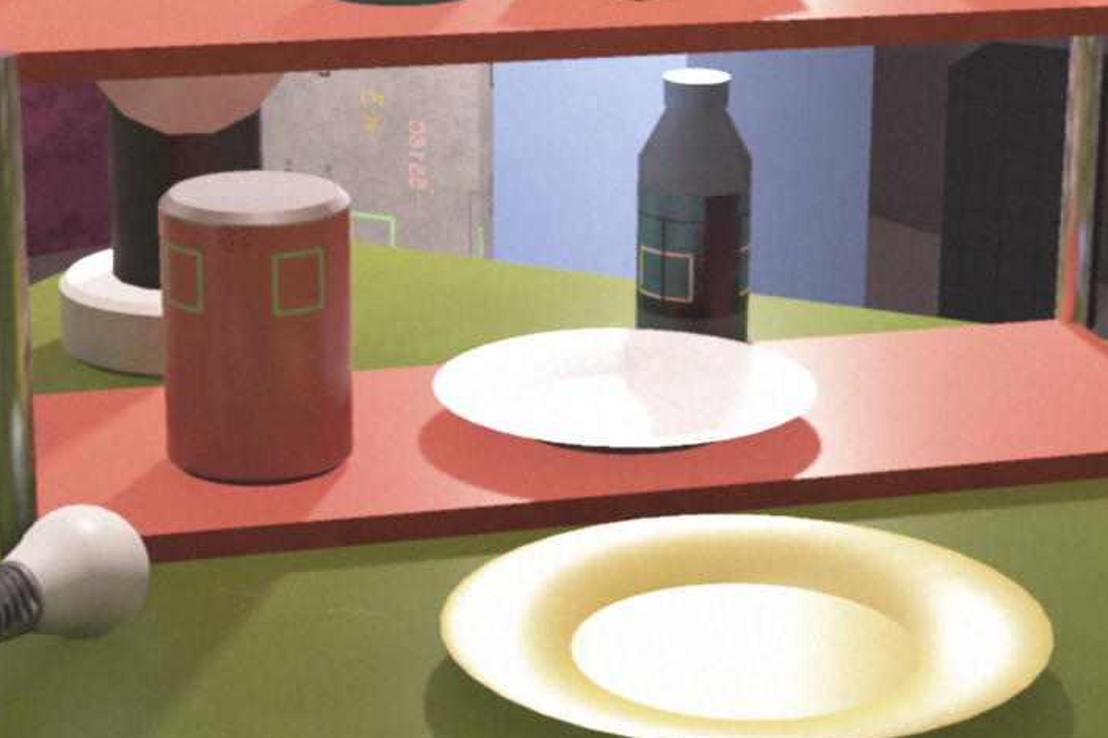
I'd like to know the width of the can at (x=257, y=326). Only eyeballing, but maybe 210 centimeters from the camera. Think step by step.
Depth ≈ 117.2 cm
Opposite edges: (164, 330), (352, 327)
Apparent size = sqrt((352 - 164)^2 + (330 - 327)^2) = 188 px
Focal length ≈ 3030 px
True size = depth * apparent size / focal length = 117.2 * 188 / 3030 = 7.3 cm
